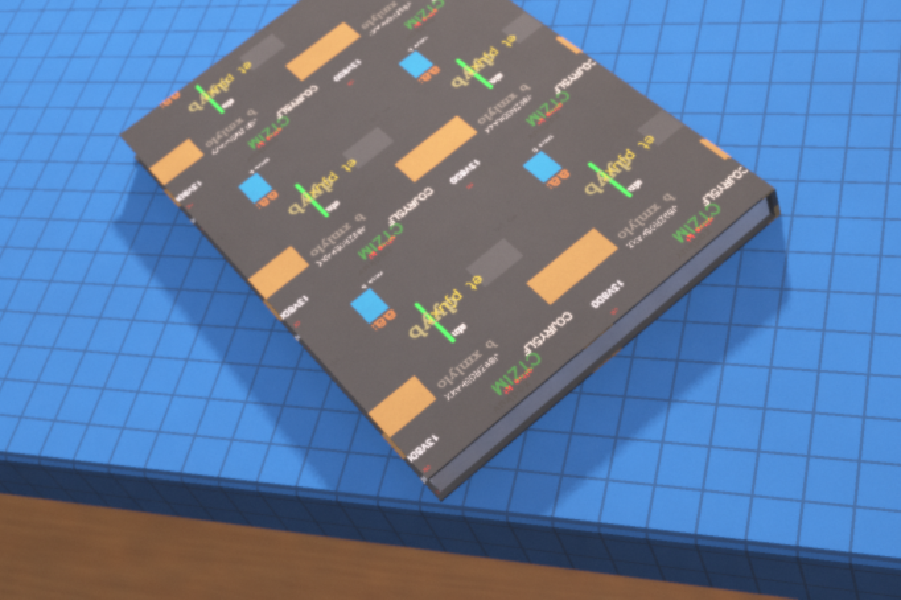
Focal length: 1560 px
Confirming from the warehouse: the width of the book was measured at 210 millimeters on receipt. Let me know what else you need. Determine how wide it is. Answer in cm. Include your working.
Real size = 21.0 cm (as stated)
Answer: 21.0 cm
